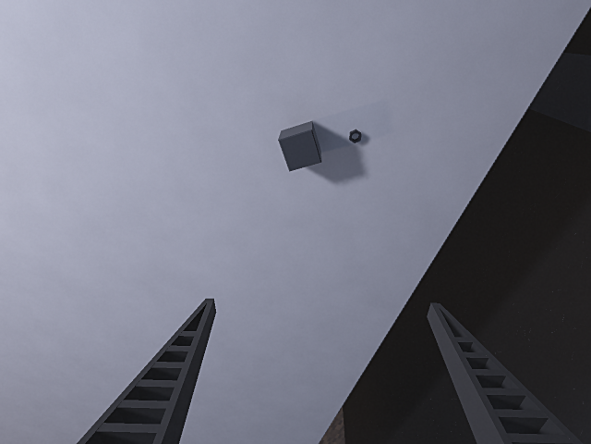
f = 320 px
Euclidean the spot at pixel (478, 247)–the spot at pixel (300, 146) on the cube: 659 millimetres
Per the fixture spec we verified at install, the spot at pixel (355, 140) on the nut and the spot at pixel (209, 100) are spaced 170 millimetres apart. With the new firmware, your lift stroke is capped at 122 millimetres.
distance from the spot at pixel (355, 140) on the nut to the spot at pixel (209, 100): 170 millimetres
